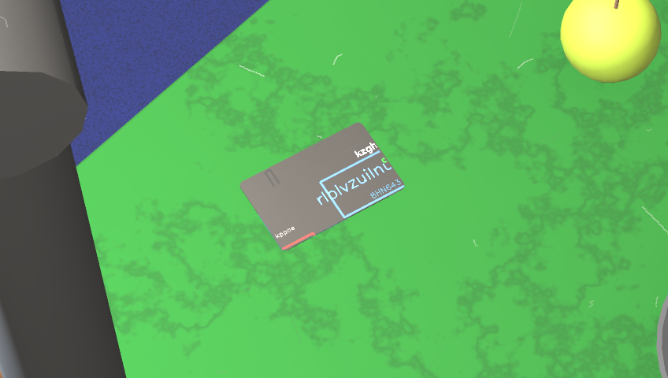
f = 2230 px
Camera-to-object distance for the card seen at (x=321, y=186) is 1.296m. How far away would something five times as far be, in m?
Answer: 6.48m
